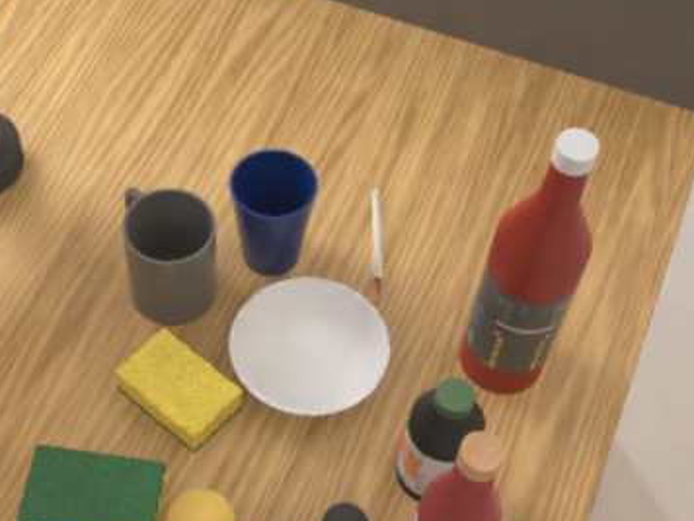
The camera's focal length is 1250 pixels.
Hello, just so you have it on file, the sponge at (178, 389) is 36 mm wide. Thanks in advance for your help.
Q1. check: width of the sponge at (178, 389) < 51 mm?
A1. yes

